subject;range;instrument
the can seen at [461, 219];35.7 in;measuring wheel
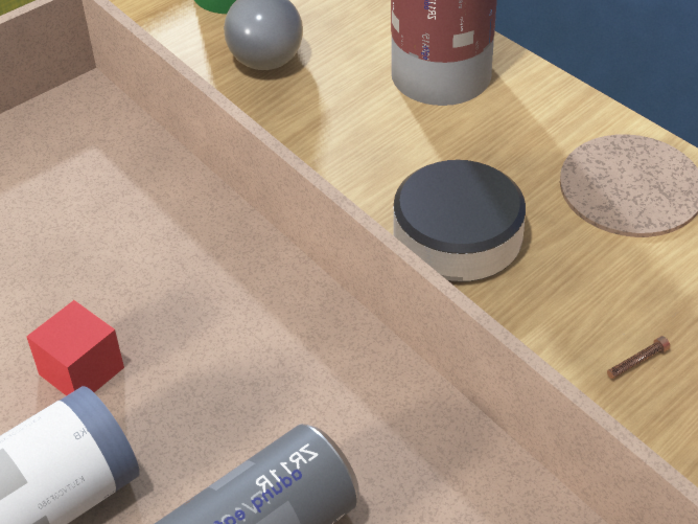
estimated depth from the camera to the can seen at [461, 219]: 35.7 in
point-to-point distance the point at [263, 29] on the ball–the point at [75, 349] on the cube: 13.7 in
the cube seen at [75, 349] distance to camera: 32.6 in
